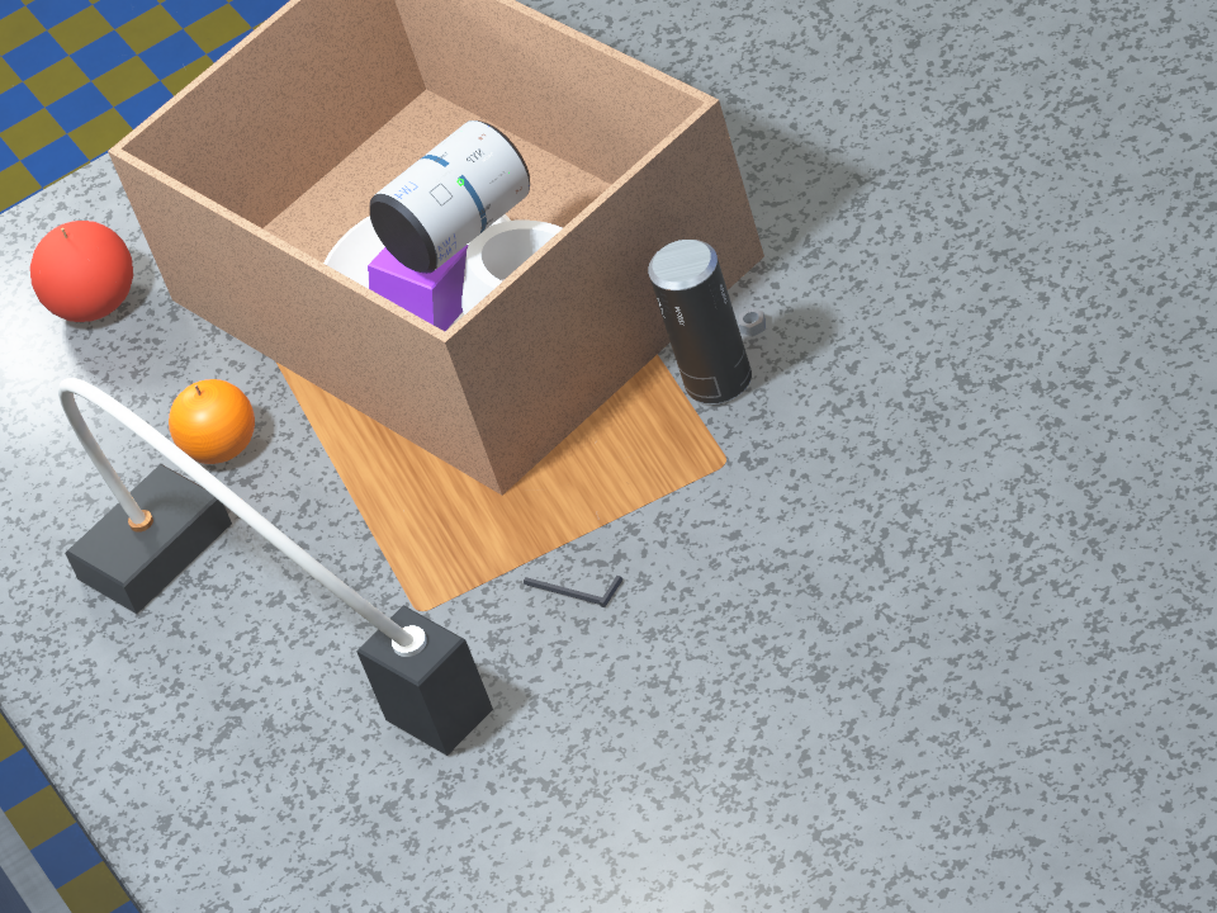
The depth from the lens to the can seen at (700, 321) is 3.21 m.
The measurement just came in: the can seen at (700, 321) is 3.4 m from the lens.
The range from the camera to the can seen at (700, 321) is 3.4 m.
